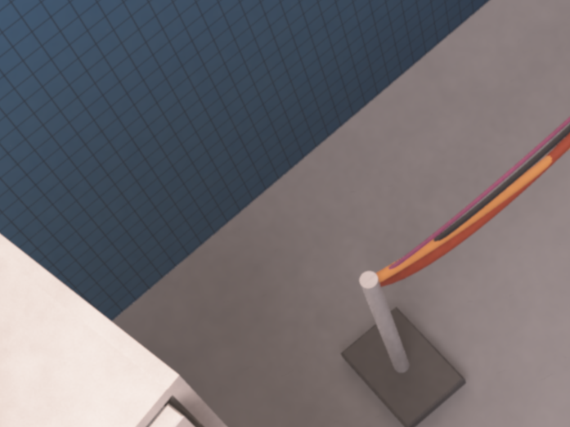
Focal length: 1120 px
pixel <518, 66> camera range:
44.2 inches
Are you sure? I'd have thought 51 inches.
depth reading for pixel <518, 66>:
44.2 inches
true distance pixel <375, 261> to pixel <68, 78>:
15.4 inches
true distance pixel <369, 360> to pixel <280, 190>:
8.3 inches
